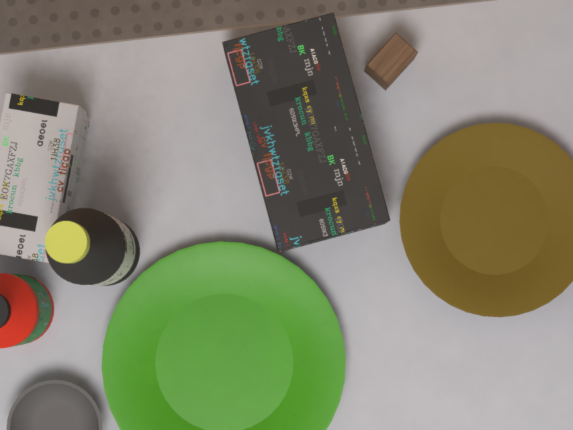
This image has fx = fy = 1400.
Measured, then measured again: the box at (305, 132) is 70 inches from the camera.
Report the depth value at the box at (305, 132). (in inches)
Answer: 70 inches
